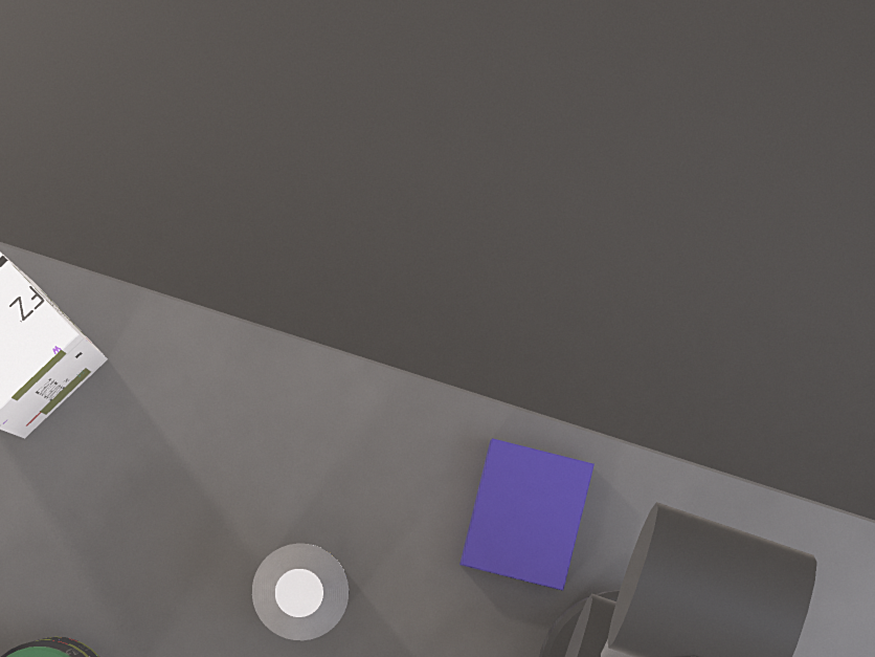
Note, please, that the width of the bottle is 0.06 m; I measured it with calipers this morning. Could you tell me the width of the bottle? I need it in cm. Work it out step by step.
Actual size ≈ 6.0 cm (given)
No estimate is needed, so the answer is 6.0 cm.
